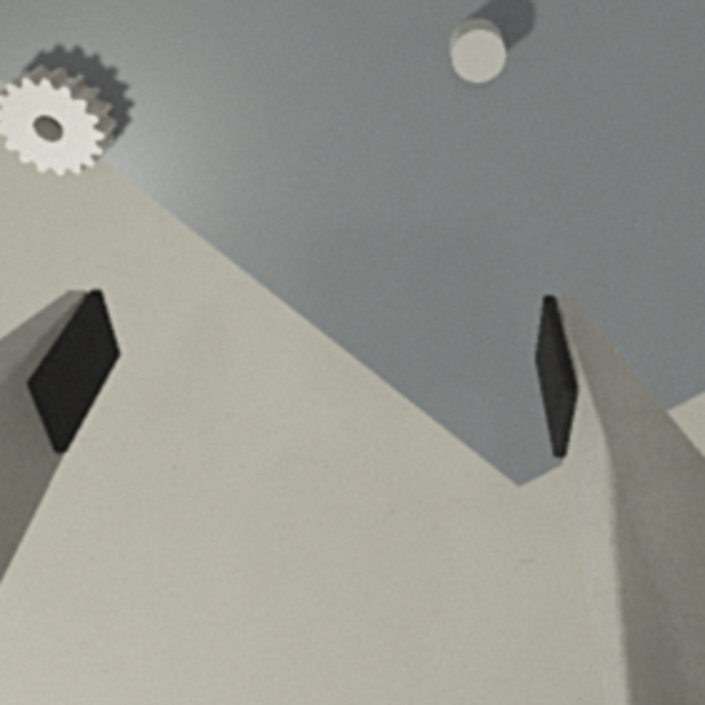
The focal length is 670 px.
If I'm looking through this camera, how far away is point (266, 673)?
48.3 cm

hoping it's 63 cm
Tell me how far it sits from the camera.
48.3 cm

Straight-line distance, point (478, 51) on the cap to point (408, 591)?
31.3 cm

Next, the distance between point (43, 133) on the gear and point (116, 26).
4.3 cm

